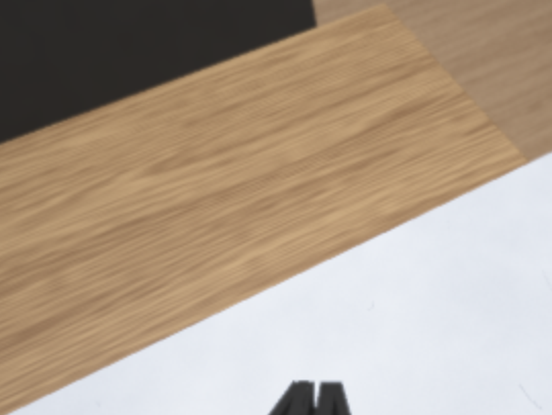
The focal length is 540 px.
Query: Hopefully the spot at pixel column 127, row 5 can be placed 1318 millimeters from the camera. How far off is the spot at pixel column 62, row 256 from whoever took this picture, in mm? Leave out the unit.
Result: 255
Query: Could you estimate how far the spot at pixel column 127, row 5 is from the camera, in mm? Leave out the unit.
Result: 457
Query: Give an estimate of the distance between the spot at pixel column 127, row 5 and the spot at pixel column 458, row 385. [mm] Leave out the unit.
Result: 391
